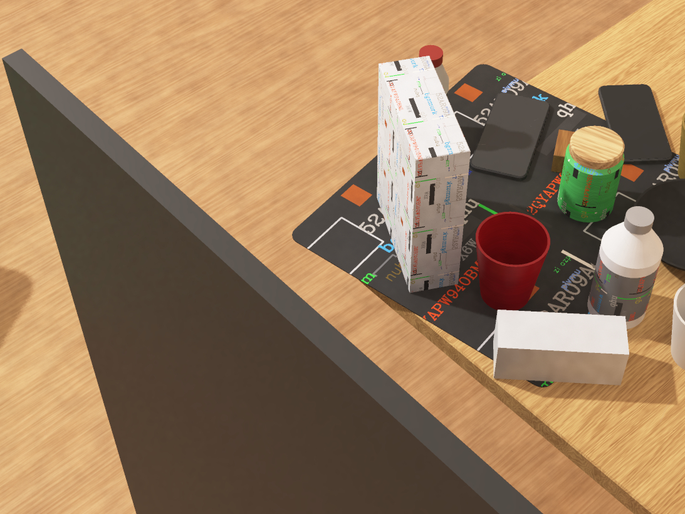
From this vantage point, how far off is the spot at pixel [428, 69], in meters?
around 1.32m
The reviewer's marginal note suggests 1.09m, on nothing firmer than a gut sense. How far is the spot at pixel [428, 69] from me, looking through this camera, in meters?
around 1.32m
